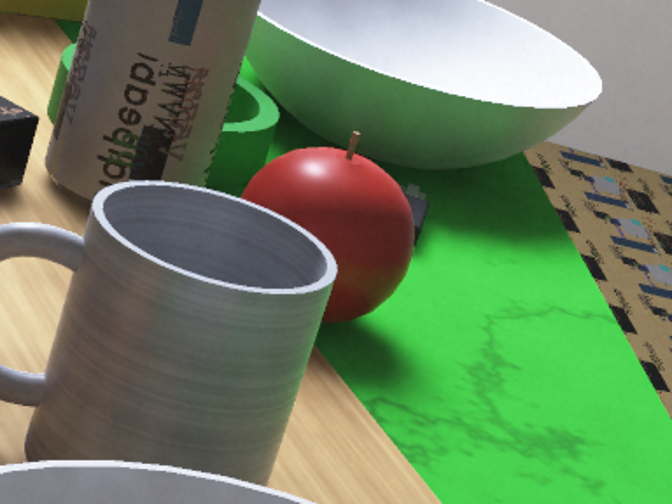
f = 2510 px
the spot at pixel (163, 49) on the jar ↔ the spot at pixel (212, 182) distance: 4 in
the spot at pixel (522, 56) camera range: 47 in
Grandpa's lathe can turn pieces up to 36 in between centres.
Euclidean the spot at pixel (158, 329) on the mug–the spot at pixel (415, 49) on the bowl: 20 in
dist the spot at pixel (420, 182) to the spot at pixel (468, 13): 6 in
